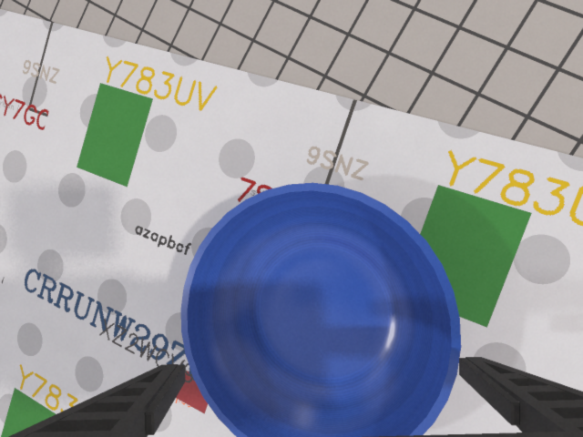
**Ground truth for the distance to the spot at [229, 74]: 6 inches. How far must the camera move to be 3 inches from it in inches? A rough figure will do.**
3 inches.

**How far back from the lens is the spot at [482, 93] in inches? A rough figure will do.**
~5 inches.

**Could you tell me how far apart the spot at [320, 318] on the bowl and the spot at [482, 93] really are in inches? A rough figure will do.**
~4 inches.

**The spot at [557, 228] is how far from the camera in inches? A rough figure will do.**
~5 inches.

